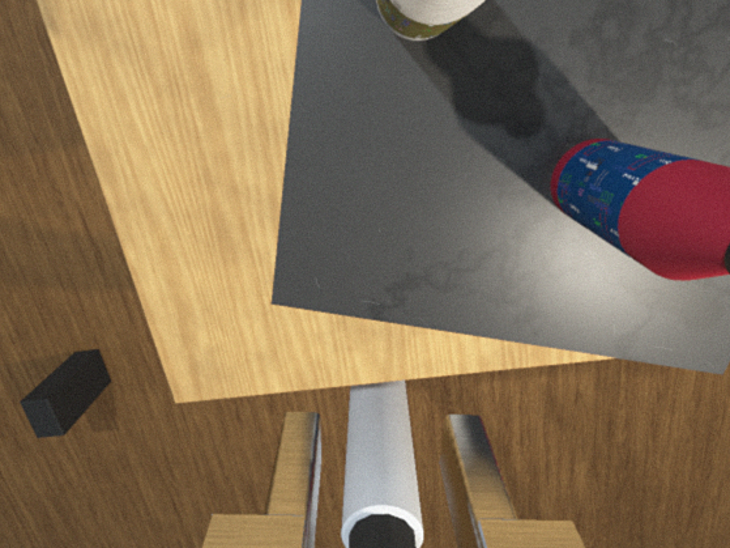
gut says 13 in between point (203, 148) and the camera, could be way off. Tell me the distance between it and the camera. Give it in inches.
15
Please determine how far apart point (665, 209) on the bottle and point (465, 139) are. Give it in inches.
6.5
